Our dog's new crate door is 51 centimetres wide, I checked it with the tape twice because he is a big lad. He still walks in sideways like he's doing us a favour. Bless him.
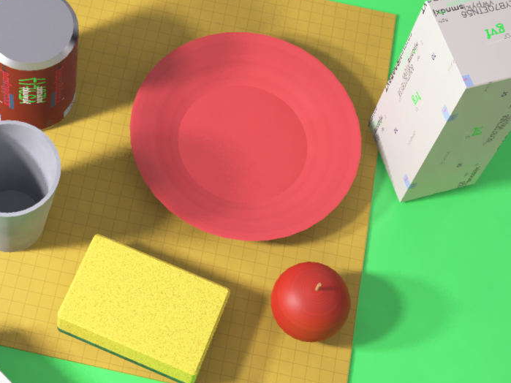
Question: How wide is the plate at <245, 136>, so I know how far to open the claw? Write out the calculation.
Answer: Distance from the camera: about 109.1 cm
Edges: (130, 136), (360, 136)
Apparent span = 360 - 130 = 230 px
Focal length: about 1360 px
True span = distance from the camera * apparent span / focal length = 109.1 * 230 / 1360 = 18.5 cm
